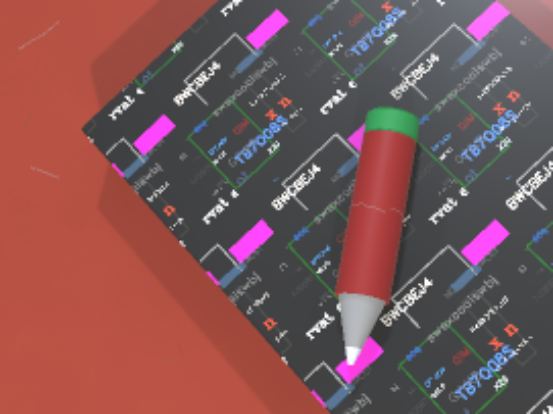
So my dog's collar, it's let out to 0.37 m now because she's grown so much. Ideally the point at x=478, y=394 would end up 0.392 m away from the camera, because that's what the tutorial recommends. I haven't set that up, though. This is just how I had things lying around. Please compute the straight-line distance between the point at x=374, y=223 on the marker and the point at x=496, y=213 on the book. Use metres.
0.045 m.
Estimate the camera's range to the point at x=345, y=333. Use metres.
0.339 m.
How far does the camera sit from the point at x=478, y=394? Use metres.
0.334 m.
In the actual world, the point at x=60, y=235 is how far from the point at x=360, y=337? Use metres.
0.151 m.
